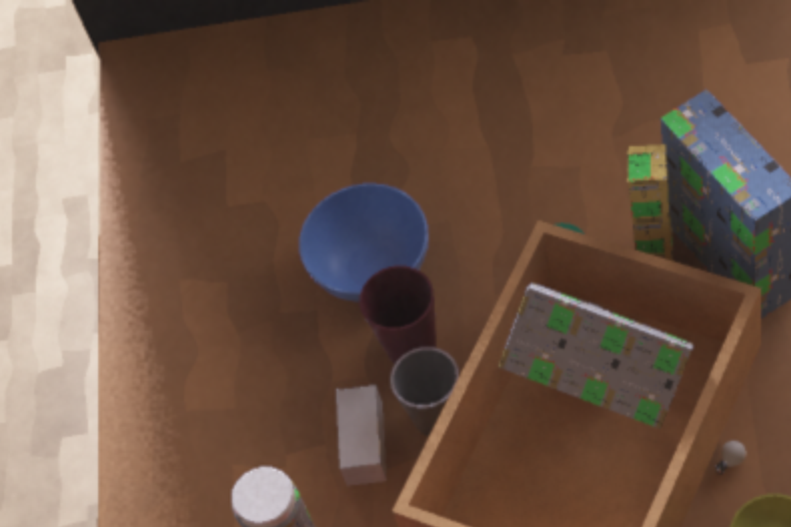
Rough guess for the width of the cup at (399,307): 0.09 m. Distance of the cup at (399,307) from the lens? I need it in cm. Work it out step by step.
True span ≈ 7.7 cm
Edges: (370, 323), (433, 298)
Span in pixels = √((433 - 370)² + (323 - 298)²) = 68 px
Focal length ≈ 1950 px
Distance from the camera = focal length · true span / span in pixels = 1950 · 7.7 / 68 = 220.8 cm
